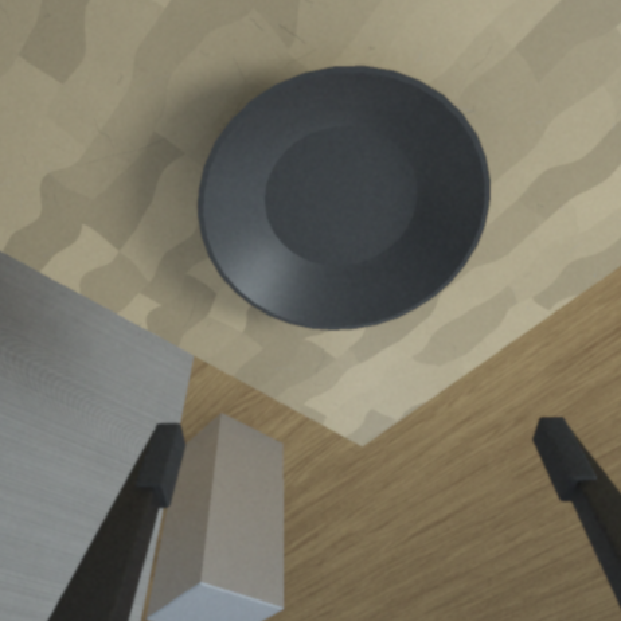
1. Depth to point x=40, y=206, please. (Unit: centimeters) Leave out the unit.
26.9
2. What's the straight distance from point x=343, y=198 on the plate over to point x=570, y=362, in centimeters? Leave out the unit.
173.8
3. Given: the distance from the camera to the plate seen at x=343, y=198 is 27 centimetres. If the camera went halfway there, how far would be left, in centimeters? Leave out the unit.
13.5
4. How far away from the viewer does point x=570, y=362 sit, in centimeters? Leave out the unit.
174.5
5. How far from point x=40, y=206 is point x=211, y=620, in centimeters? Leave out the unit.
157.7
